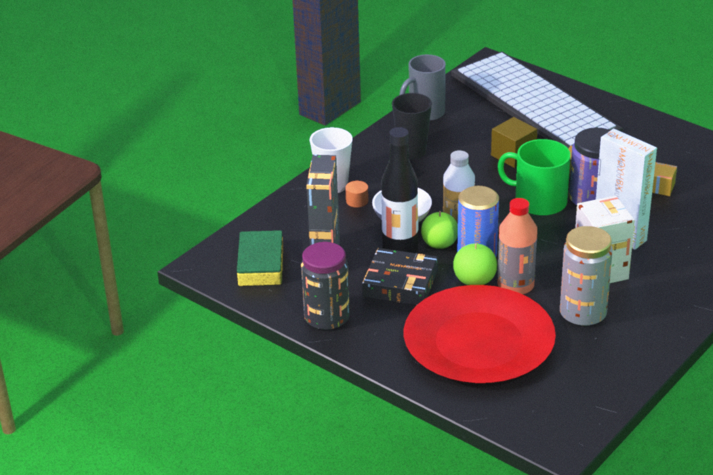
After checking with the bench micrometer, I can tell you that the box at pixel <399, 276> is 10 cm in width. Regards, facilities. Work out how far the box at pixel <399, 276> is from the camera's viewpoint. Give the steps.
Physical size ≈ 10.0 cm (from the question)
Edge pixels: (367, 271), (432, 281)
Apparent size = sqrt((432 - 367)^2 + (281 - 271)^2) = 66 px
Focal length ≈ 1540 px
Distance = focal length * physical size / apparent size = 1540 * 10.0 / 66 = 233.3 cm
